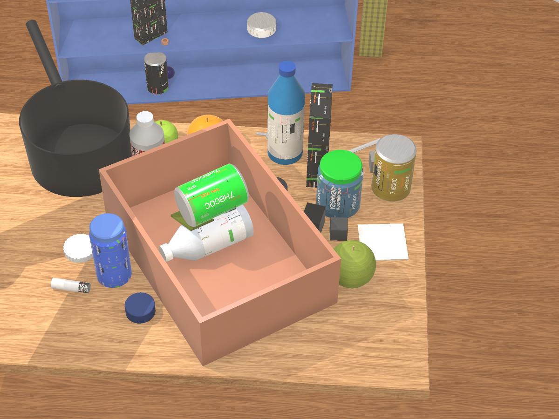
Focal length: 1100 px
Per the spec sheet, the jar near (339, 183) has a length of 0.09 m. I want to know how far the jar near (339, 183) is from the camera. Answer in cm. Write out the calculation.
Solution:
Real span = 9.0 cm (your figure)
Endpoints: (337, 217), (341, 150)
Apparent span = √((341 - 337)² + (217 - 150)²) = 67 px
Distance = focal length · real span / apparent span = 1100 · 9.0 / 67 = 147.8 cm
